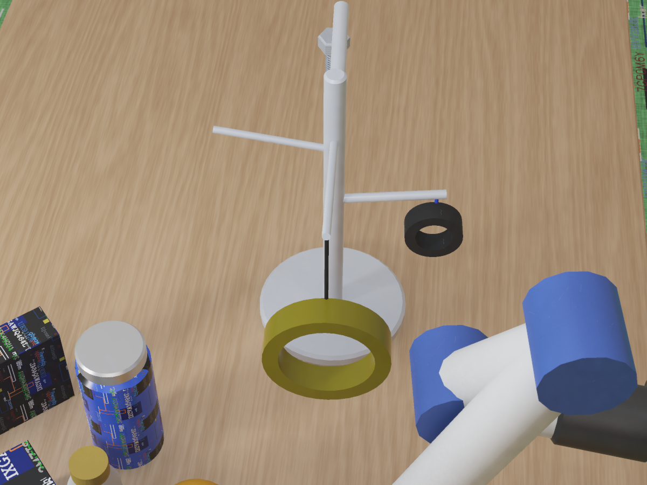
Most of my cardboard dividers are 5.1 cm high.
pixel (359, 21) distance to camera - 148.8 cm
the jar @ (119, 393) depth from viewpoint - 100 cm
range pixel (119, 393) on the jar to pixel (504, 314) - 39 cm
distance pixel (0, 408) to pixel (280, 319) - 27.7 cm
